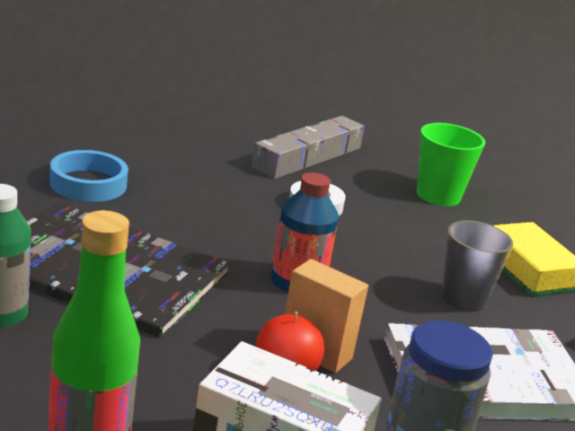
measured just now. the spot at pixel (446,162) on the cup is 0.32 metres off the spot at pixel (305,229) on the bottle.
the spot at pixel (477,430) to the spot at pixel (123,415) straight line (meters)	0.35
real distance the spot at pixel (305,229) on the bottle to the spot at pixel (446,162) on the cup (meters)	0.32
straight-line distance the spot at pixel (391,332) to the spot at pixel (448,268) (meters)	0.12
